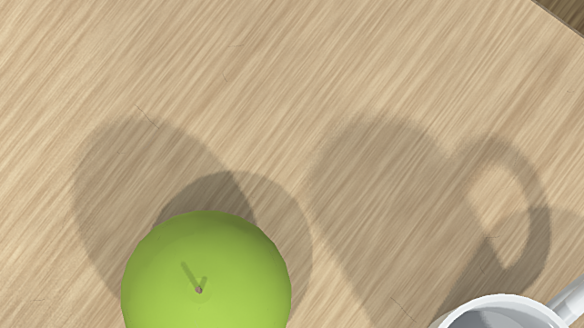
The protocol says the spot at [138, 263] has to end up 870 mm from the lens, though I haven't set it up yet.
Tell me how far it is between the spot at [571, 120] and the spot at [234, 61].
171 mm

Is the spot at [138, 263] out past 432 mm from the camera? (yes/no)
yes

